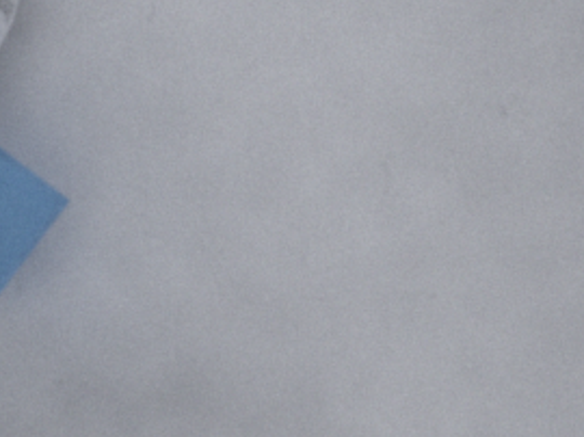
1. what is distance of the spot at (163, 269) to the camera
About 121 millimetres
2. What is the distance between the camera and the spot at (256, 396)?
About 126 millimetres
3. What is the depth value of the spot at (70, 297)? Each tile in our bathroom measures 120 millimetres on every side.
About 117 millimetres
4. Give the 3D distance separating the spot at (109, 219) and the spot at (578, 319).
About 87 millimetres
